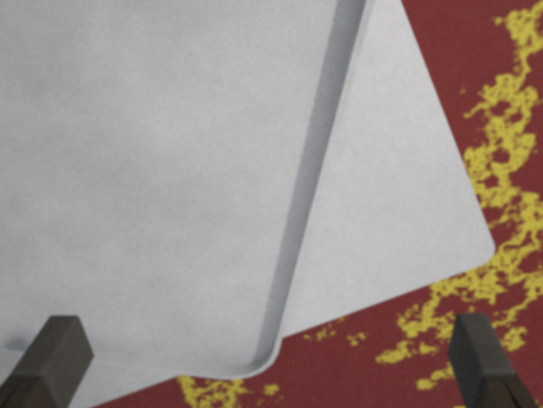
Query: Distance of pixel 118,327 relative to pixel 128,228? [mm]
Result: Estimated: 86 mm.
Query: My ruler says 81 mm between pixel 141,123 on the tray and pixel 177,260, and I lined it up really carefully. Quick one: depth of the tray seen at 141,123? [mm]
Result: The depth is 194 mm.
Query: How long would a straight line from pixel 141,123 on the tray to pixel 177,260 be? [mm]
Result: I get 81 mm.
